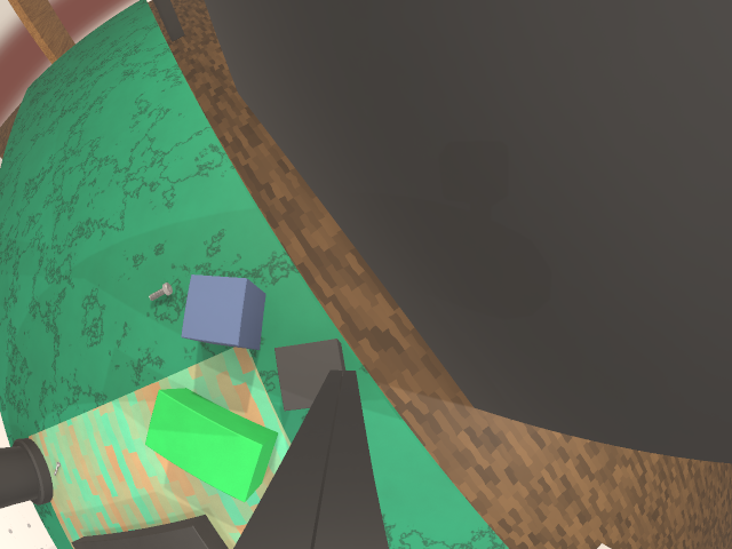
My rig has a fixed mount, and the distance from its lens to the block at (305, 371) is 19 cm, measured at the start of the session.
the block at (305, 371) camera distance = 19 cm.
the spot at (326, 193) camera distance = 89 cm.
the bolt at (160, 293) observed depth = 24 cm.
